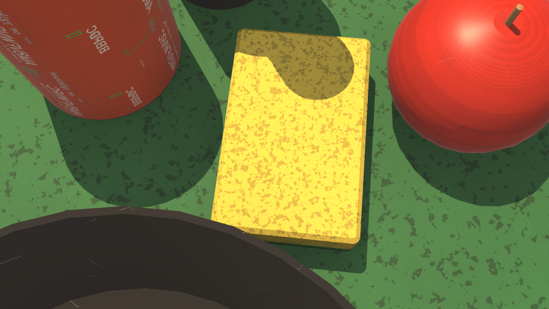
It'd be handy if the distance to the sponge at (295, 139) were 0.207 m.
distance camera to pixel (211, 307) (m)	0.227
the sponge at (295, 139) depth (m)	0.228
